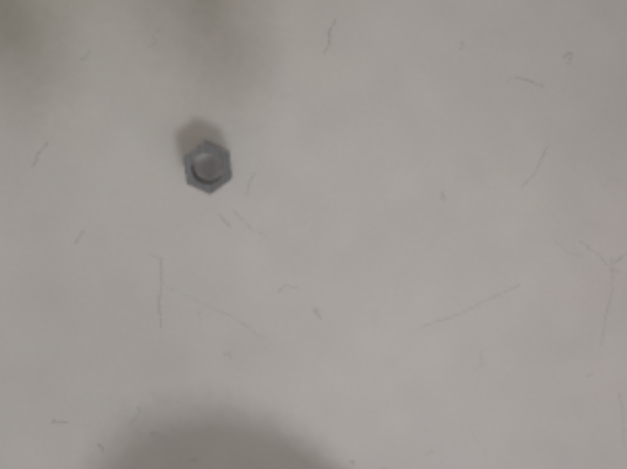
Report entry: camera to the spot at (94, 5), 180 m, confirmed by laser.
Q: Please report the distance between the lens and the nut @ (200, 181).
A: Around 186 mm.
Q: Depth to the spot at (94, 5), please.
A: Roughly 180 mm. The 180 m figure must have the wrong number or unit.
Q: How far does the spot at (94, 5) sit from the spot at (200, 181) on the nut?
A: Roughly 42 mm.
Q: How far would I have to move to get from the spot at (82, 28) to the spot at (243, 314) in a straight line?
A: About 71 mm, straight-line.
